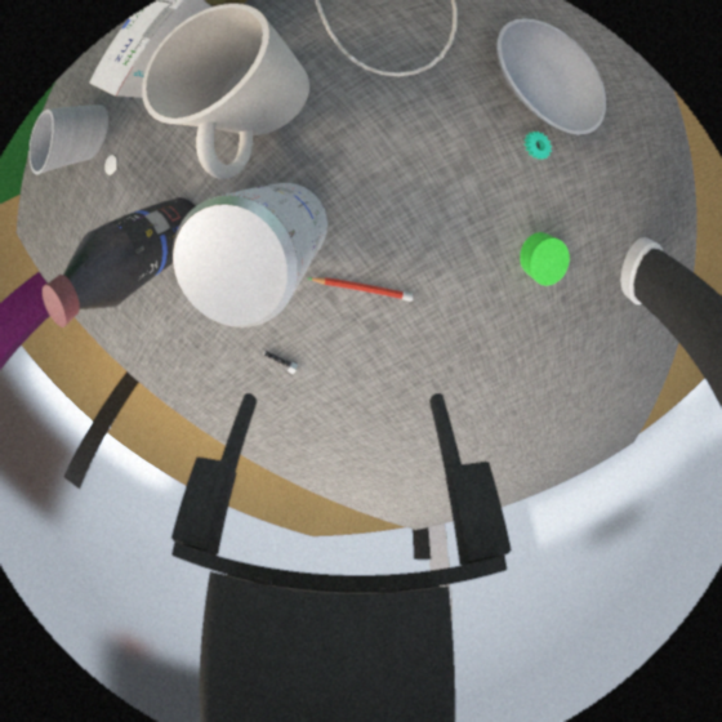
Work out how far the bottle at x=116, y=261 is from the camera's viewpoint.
3.9 inches.
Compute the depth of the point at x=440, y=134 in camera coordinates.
5.4 inches.
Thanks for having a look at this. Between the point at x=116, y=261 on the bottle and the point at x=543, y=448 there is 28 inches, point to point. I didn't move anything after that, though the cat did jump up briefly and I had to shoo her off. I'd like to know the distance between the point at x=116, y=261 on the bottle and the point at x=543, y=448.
28 inches.
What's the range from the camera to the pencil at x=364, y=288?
9 inches.
